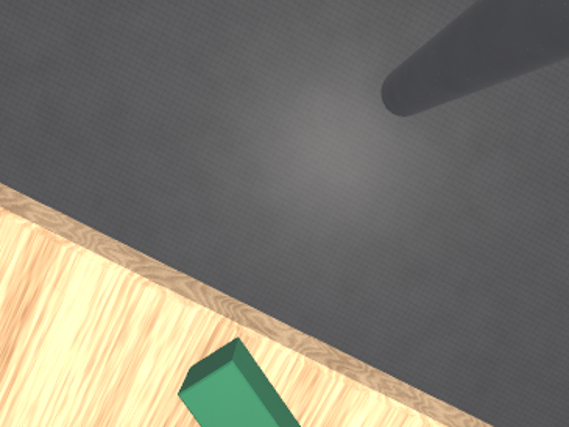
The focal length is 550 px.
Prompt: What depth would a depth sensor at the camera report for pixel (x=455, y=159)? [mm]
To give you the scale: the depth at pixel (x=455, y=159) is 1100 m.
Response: 1100 m can't be right. It looks like about 1068 millimetres.

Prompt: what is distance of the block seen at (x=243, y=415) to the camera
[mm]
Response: Around 153 millimetres

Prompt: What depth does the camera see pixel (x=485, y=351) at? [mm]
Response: Around 1102 millimetres

